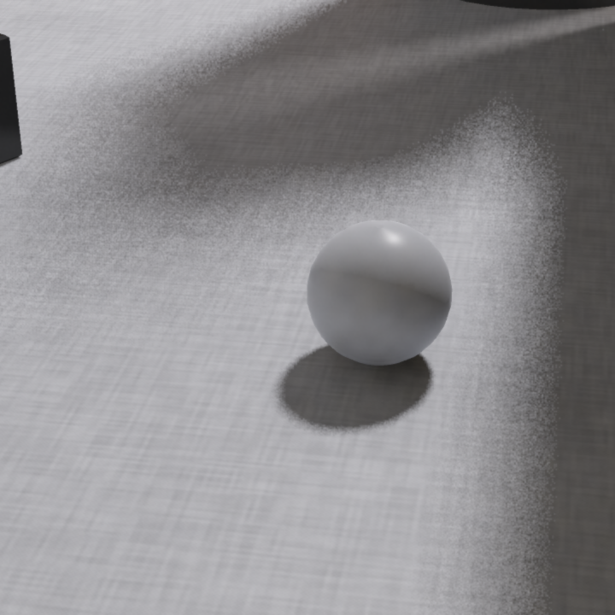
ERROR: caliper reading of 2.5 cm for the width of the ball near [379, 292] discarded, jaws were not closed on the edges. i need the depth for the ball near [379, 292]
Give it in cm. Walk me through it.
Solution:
Actual size ≈ 2.5 cm
Edges: (307, 292), (451, 292)
Apparent size = 451 − 307 = 144 px
Focal length ≈ 1440 px
Depth = focal length × actual size / apparent size = 1440 × 2.5 / 144 = 25.0 cm
